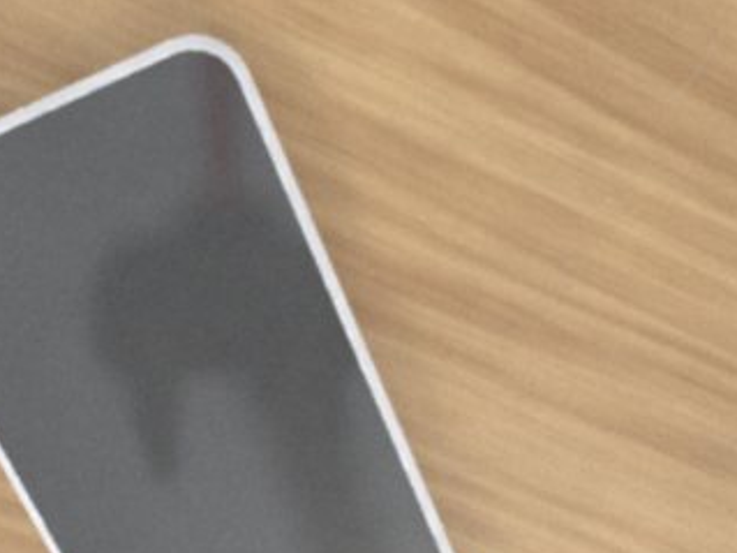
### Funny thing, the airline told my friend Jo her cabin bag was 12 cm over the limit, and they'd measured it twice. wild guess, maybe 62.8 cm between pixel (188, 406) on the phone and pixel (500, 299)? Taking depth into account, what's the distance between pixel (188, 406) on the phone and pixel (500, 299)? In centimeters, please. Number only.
6.2

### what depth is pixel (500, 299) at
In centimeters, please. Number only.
20.3

